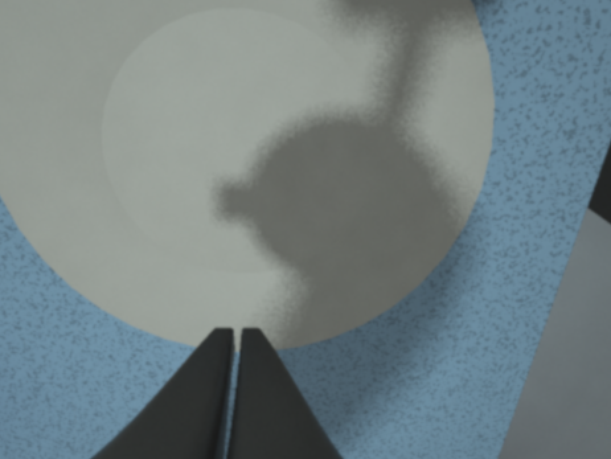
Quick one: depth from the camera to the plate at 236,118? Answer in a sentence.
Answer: The depth is 190 millimeters.
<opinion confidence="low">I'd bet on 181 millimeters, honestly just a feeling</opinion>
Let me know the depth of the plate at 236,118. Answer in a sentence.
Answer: The depth is 190 millimeters.
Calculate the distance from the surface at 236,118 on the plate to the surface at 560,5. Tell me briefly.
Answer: 139 millimeters or so.
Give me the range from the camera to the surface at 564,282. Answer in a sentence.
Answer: That's 1199 millimeters.
